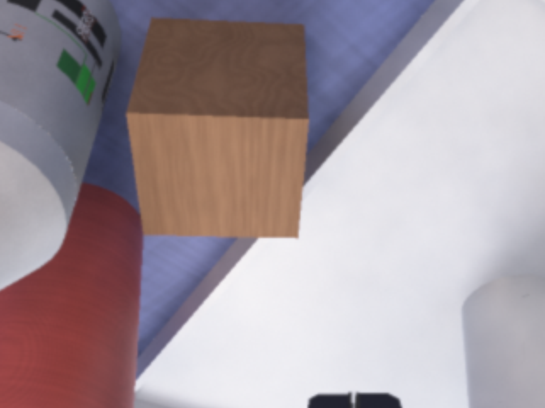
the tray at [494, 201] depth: 28 cm.
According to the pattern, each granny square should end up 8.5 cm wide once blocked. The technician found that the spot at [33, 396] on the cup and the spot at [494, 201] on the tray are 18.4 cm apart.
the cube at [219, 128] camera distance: 19.3 cm.
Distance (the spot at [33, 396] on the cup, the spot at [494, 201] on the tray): 18.4 cm.
